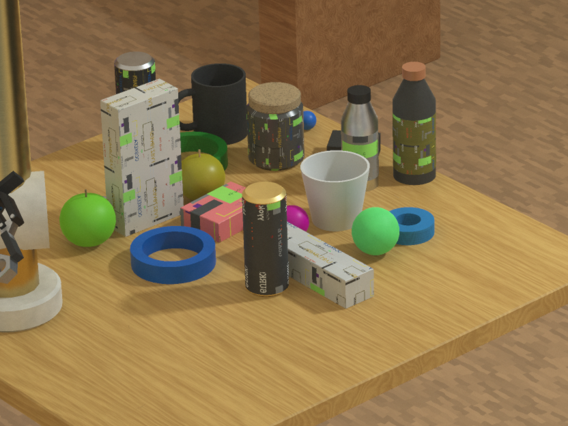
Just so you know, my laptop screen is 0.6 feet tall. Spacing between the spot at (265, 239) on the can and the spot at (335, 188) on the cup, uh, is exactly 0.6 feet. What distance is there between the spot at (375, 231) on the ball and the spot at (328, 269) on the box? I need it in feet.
0.3 feet.

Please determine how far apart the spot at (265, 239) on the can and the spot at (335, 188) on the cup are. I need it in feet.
0.6 feet.

